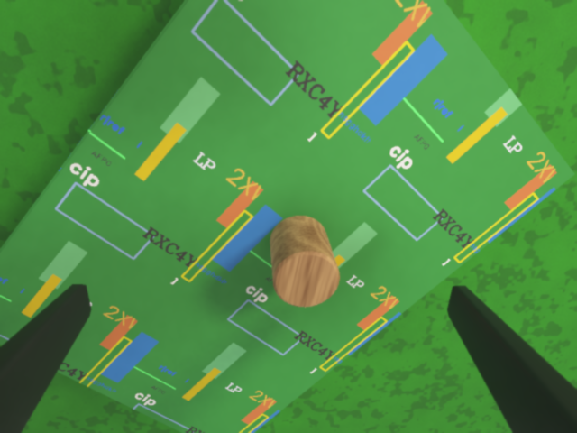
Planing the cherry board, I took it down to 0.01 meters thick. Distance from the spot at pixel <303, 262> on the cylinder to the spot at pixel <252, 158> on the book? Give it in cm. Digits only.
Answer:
4.2
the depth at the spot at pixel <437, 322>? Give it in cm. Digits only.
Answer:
23.4
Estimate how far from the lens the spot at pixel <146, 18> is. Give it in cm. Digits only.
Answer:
15.4
